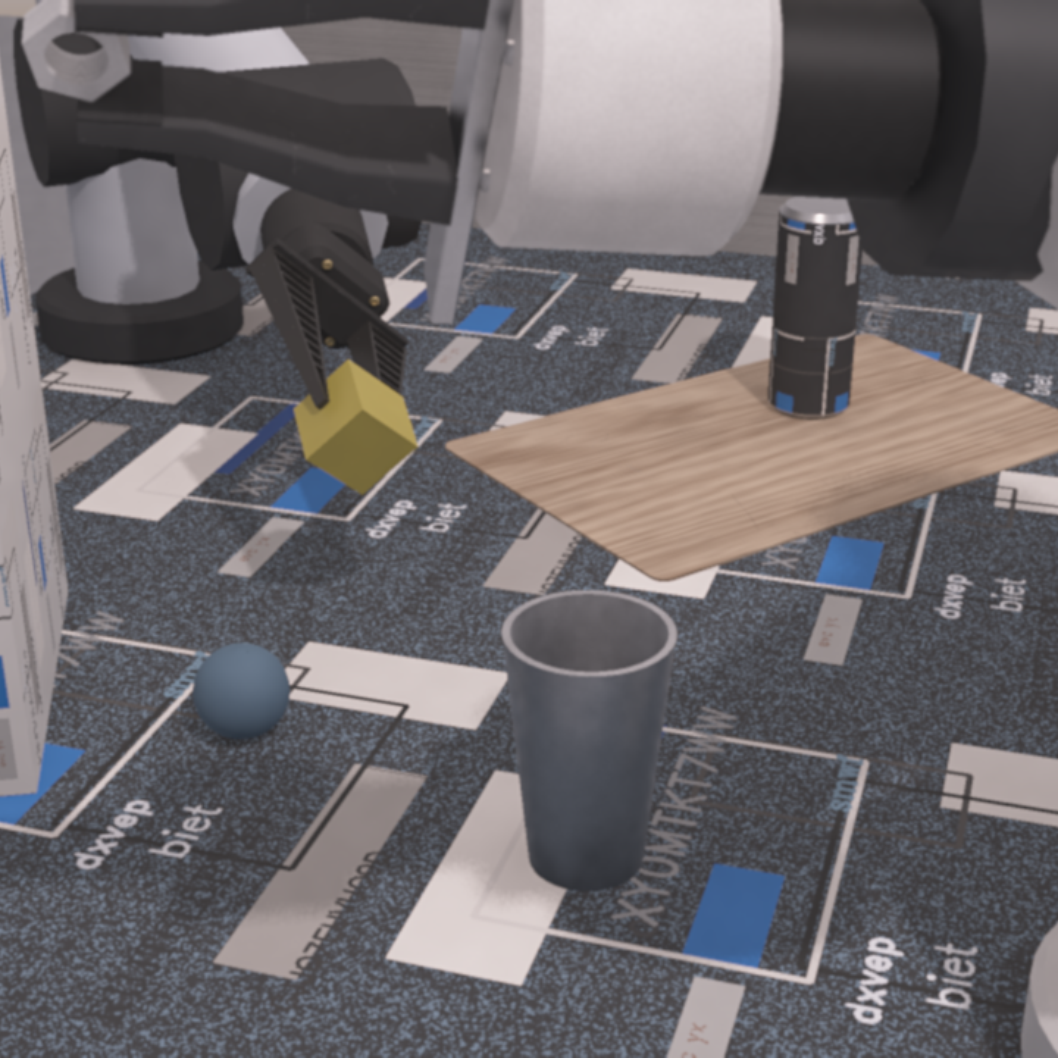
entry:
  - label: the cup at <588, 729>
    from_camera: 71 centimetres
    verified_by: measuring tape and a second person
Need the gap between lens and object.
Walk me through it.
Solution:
Distance ≈ 71.0 cm (your figure)
There's nothing to calculate: the depth is 71.0 cm.
